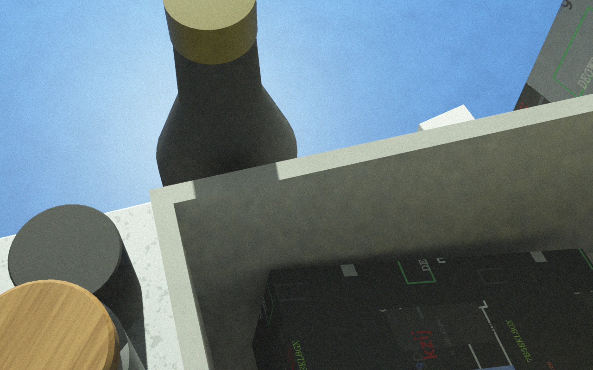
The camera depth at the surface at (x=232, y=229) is 31 cm.
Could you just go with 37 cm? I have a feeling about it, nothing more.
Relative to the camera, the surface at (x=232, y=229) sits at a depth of 31 cm.
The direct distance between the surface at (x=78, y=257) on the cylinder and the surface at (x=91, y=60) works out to 125 cm.
